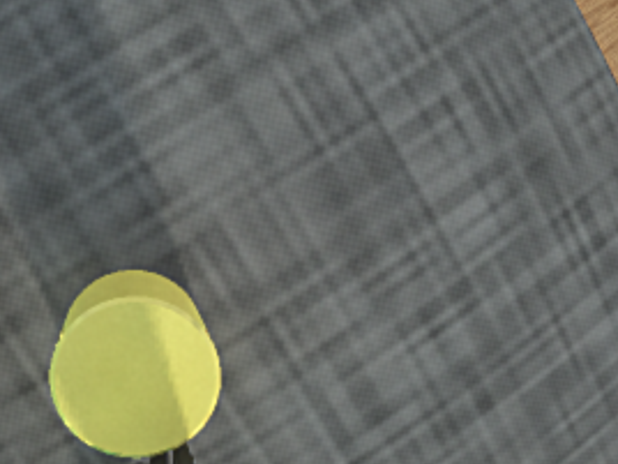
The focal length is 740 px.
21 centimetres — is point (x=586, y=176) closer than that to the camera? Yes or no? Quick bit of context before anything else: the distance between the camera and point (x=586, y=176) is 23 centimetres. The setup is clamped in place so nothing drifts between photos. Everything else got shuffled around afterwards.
No.
